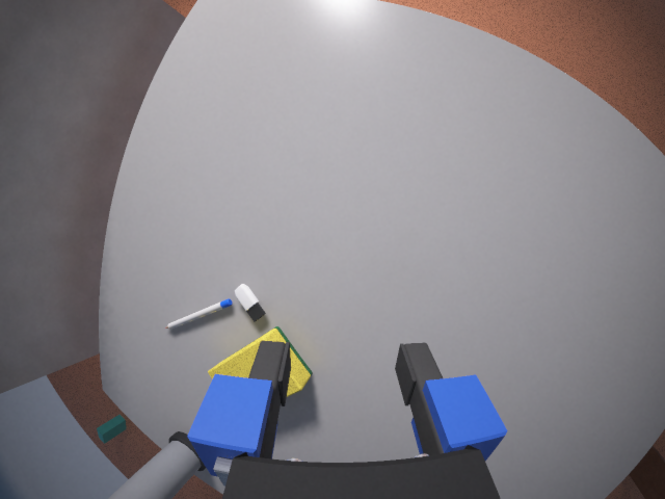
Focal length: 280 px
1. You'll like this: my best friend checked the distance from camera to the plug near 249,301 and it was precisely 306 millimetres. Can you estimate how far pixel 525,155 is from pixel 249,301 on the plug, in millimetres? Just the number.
343
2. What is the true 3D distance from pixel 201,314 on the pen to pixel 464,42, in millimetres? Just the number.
466
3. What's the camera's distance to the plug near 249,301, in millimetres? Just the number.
306
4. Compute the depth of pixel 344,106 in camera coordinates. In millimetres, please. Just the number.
272
